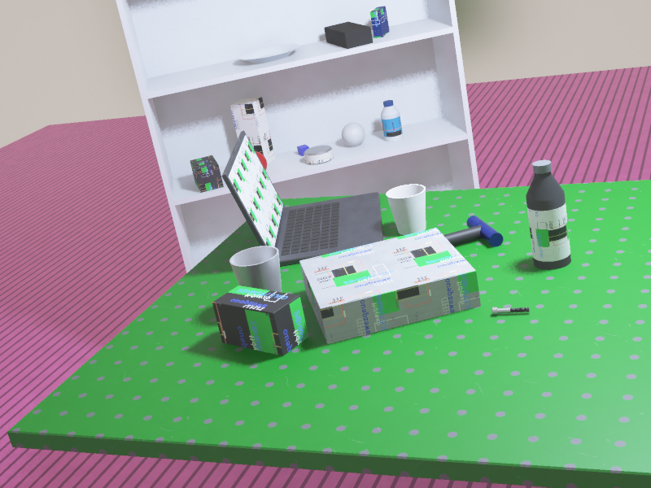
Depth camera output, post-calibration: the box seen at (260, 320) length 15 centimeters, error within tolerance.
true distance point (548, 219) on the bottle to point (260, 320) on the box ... 49 centimeters
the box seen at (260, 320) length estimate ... 15 centimeters
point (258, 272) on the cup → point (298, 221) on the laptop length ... 42 centimeters
